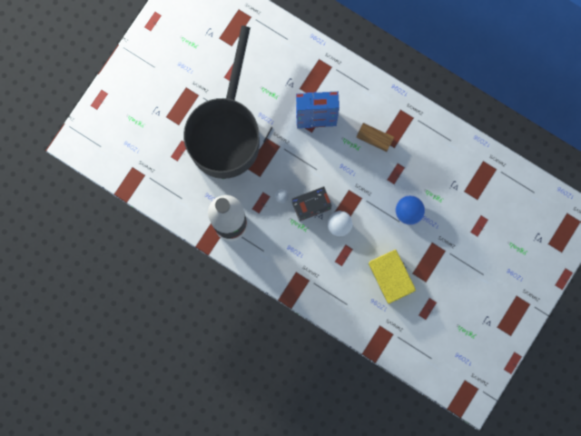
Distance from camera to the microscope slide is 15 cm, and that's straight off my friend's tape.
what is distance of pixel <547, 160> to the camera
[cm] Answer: about 315 cm
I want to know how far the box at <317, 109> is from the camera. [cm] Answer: about 227 cm
